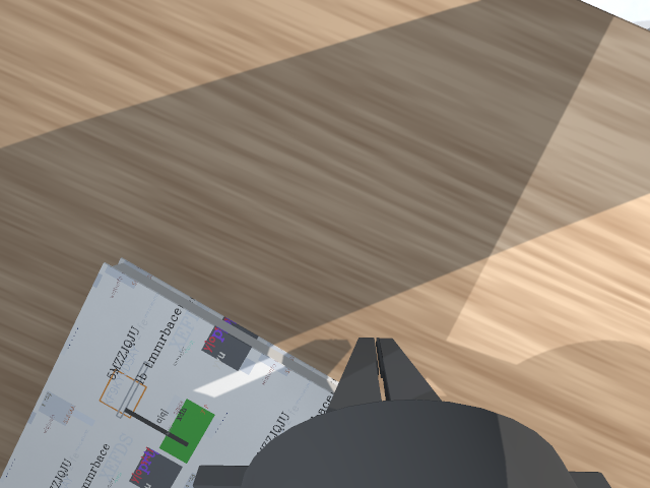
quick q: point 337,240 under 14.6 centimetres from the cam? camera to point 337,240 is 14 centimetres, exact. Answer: yes
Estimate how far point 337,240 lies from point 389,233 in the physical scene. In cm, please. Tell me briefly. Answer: Straight line: 2.1 centimetres.
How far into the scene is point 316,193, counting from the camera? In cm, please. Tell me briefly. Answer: It's 13.8 centimetres away.
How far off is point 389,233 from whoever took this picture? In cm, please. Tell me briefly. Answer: 13.8 centimetres.
